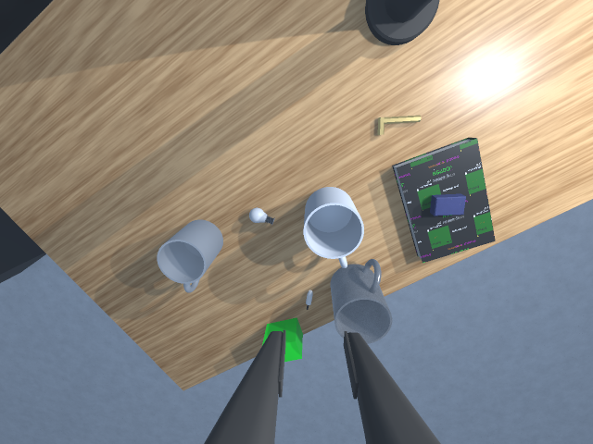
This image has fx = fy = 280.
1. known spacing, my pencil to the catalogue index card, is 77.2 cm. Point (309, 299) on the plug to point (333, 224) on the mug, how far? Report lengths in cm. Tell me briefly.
That's roughly 15.3 cm.
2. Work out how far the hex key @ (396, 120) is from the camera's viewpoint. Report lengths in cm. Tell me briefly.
About 40.9 cm from the camera.
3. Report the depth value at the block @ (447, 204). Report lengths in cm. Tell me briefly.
It's roughly 41.3 cm from the lens.
